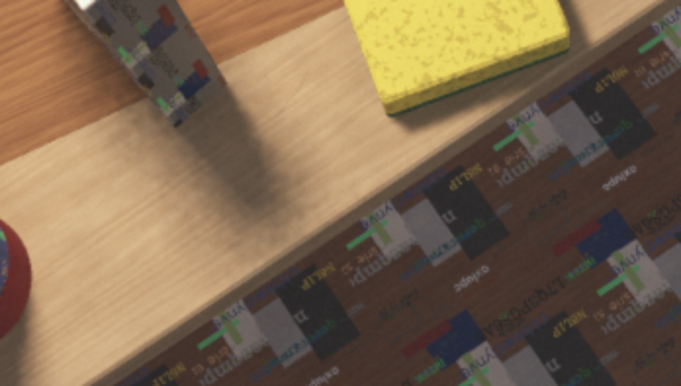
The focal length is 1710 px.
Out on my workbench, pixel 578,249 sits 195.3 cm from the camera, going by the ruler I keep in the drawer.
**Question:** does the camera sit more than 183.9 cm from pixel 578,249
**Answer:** yes

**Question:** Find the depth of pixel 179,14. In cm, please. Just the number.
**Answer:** 87.7

